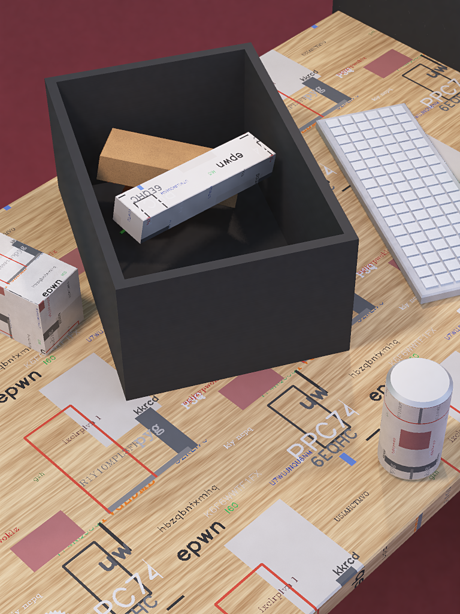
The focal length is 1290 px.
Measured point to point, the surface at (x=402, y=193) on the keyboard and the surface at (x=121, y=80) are 0.38 meters apart.
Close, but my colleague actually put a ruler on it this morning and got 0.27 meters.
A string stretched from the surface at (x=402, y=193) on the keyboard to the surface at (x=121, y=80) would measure 0.27 meters.
